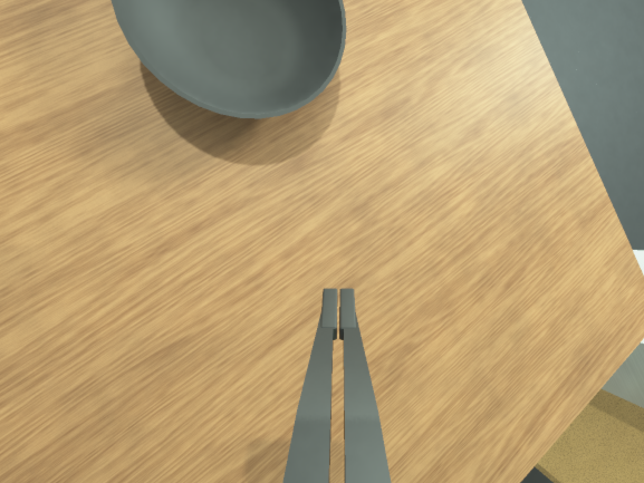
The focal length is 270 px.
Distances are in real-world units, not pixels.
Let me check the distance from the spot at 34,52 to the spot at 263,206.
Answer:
roughly 0.17 meters
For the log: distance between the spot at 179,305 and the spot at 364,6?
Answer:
roughly 0.29 meters
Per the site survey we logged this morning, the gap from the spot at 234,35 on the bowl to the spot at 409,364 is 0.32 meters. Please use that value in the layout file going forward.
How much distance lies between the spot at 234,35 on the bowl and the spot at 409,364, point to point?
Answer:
0.32 meters
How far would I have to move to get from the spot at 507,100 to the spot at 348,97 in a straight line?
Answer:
roughly 0.18 meters
